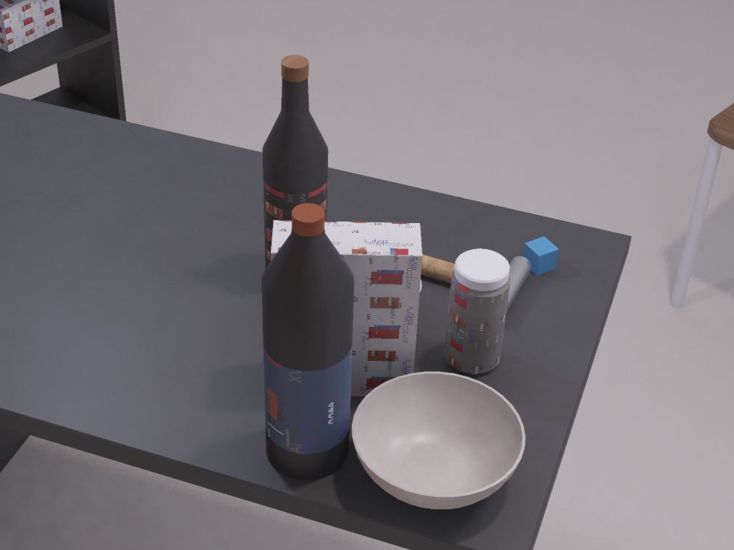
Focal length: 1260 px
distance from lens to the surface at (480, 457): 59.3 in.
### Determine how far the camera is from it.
59.3 in

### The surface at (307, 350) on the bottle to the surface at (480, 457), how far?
11.3 in

